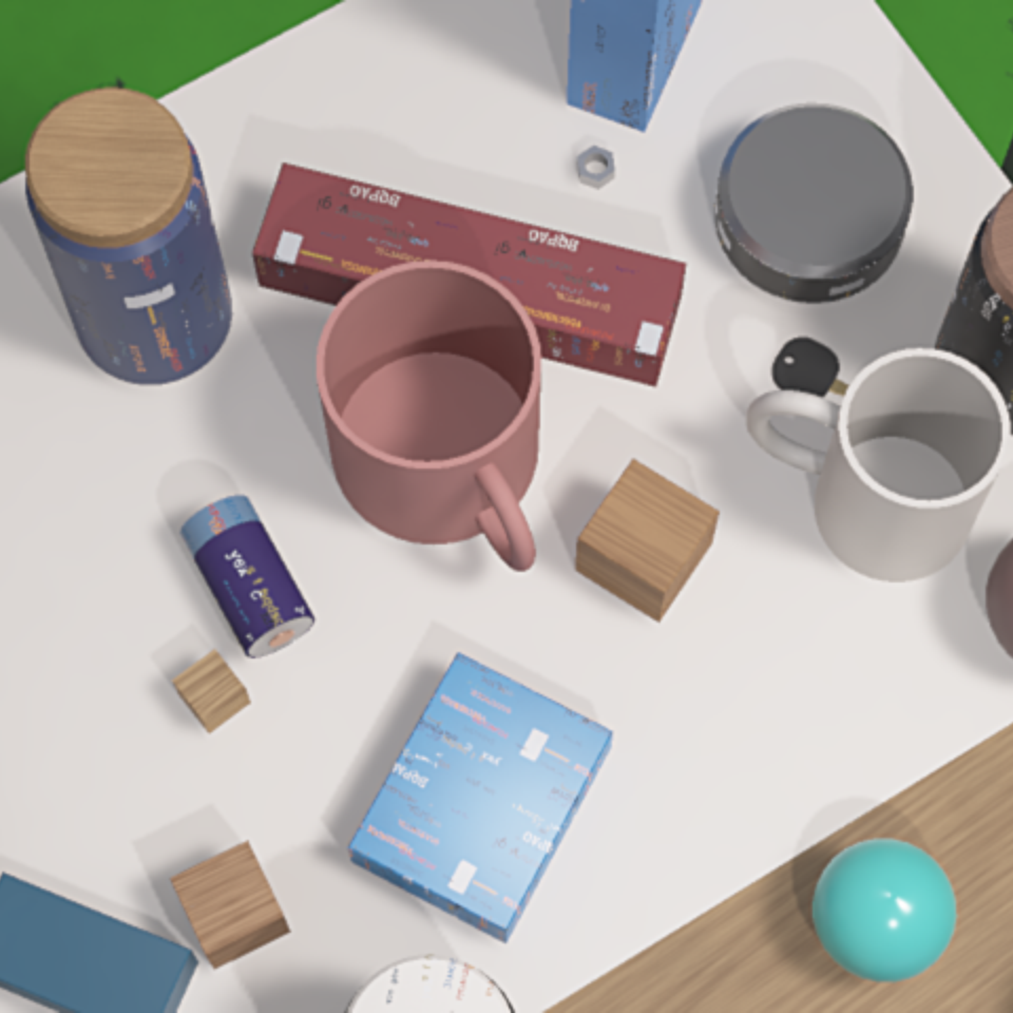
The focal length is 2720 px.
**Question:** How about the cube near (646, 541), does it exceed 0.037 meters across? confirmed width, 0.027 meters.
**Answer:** Nope.

